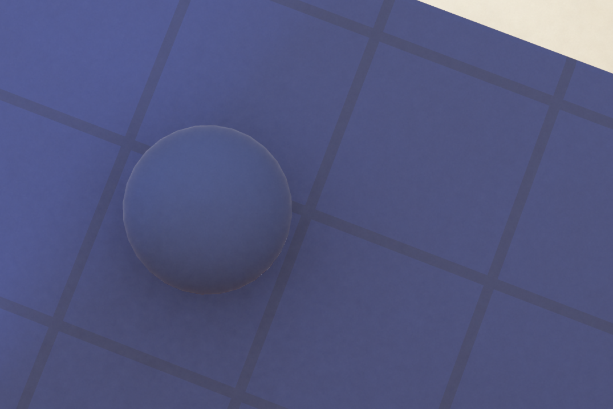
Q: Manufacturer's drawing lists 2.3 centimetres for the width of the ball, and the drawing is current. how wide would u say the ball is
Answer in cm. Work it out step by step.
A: True span = 2.3 cm (from the question)
No estimate is needed, so the answer is 2.3 cm.
